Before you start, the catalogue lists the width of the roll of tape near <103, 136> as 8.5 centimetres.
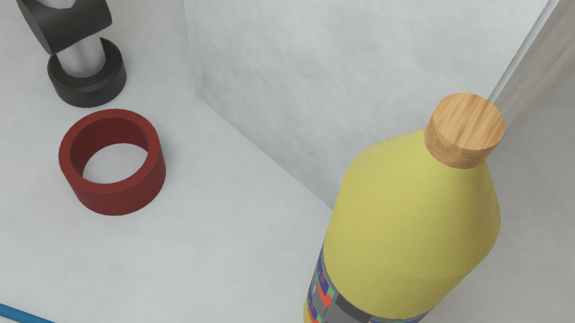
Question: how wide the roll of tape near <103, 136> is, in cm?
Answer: 8.5

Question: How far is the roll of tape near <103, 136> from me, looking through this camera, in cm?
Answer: 51.8

